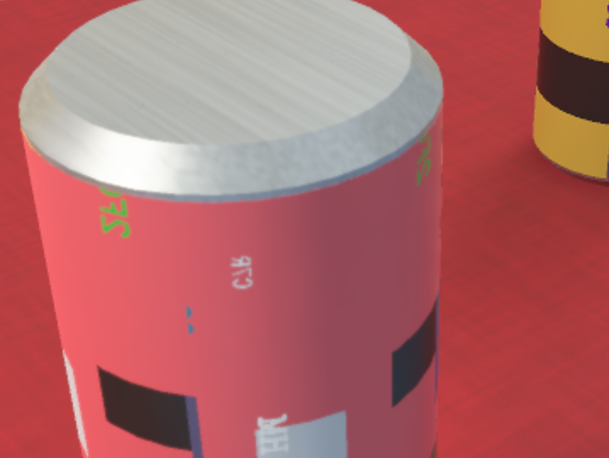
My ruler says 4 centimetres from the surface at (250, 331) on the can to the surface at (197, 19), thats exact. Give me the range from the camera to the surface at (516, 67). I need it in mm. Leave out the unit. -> 413
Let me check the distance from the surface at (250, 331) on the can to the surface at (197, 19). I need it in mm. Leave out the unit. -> 40
